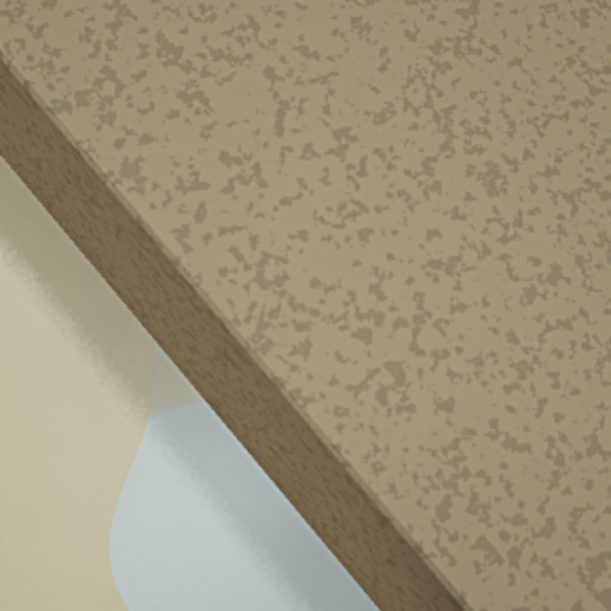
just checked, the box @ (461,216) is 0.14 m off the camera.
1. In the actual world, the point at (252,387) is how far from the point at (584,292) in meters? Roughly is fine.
0.07
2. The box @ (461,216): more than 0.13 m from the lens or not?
yes
